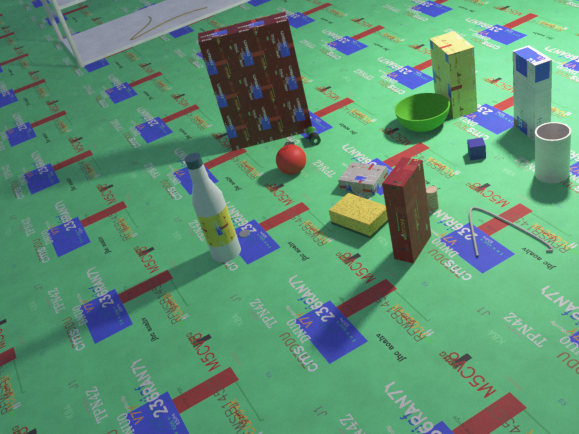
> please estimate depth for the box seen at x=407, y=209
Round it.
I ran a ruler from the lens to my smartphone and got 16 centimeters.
117 centimeters
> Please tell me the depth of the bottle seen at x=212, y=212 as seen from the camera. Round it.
129 centimeters
